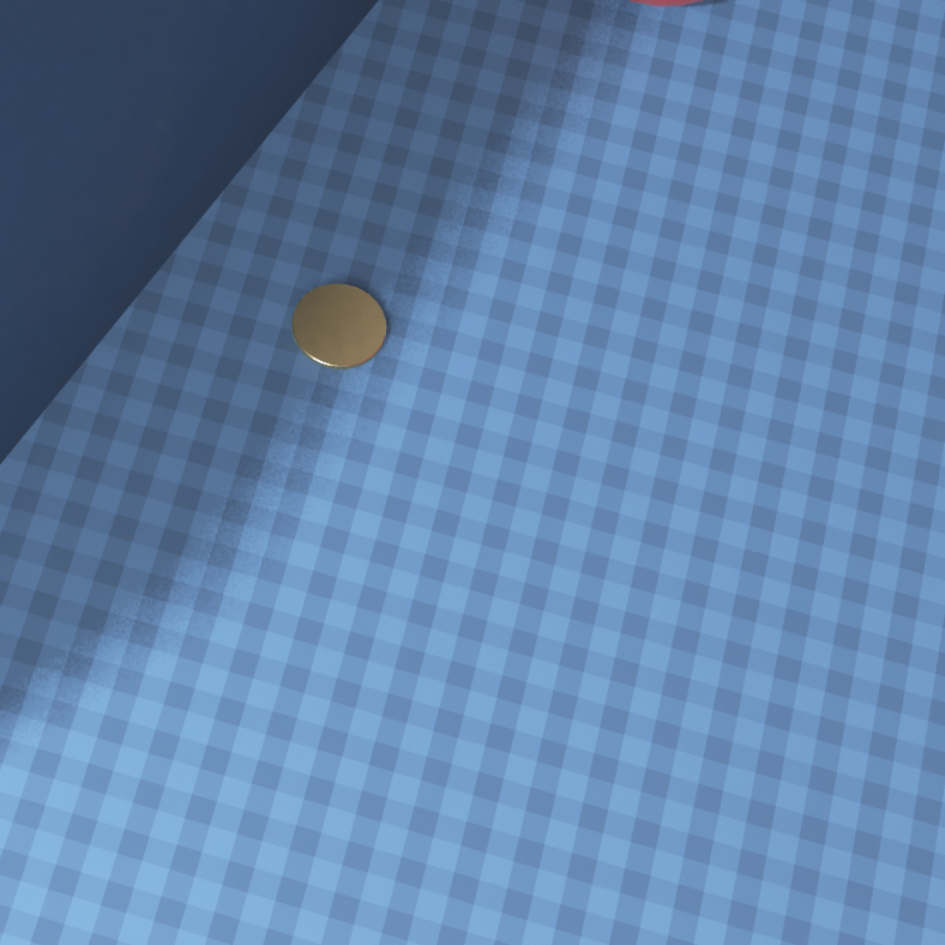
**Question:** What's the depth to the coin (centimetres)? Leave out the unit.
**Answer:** 58

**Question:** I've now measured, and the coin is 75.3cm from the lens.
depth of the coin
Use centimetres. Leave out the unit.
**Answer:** 75.3

